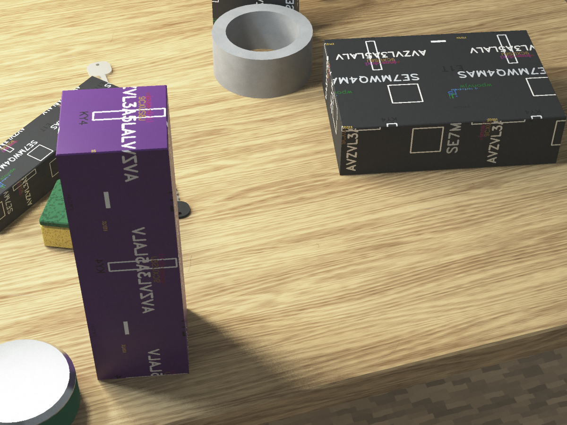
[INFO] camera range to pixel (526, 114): 0.979 m.
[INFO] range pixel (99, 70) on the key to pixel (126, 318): 0.421 m.
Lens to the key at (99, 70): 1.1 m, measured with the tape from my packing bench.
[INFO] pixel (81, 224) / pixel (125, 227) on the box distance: 0.028 m.
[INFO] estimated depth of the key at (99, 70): 1.1 m.
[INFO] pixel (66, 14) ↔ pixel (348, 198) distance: 0.429 m.
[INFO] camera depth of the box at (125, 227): 0.702 m.
